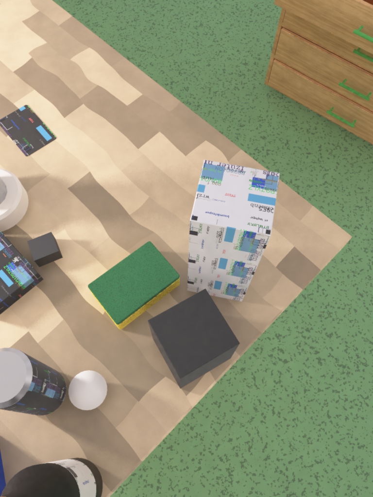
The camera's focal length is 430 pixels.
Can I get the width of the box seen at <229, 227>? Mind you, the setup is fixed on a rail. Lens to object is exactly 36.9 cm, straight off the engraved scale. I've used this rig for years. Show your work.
Depth = 36.9 cm, as given
Opposite edges: (190, 224), (269, 238)
Apparent size = √((269 - 190)² + (238 - 224)²) = 80 px
Physical size = depth × apparent size / focal length = 36.9 × 80 / 430 = 6.9 cm
